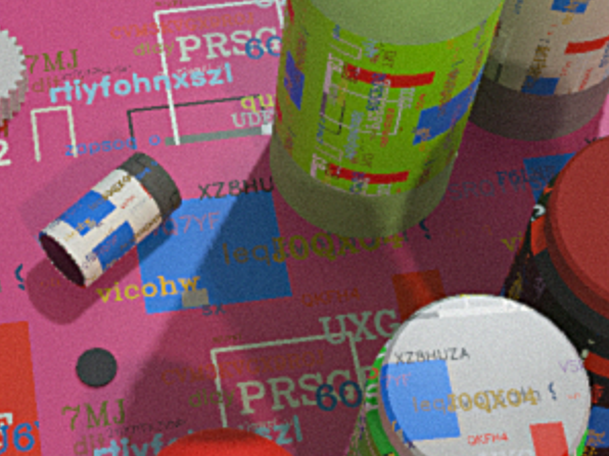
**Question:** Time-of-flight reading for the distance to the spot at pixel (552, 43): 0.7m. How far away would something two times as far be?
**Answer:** 1.4m

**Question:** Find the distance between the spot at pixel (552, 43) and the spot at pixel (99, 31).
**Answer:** roughly 0.231m

